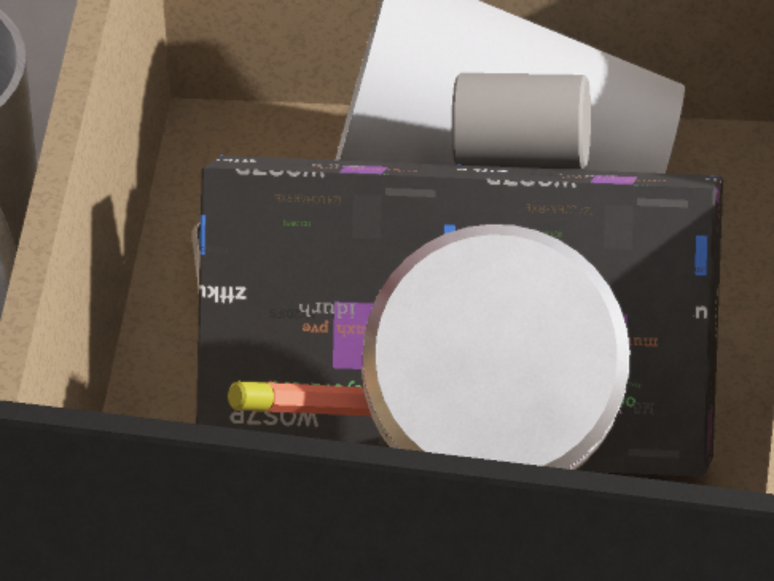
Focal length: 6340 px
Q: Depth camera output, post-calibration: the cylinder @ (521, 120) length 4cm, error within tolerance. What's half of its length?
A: 2cm
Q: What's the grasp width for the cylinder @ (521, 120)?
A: approx. 3cm
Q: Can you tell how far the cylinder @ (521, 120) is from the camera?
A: approx. 182cm
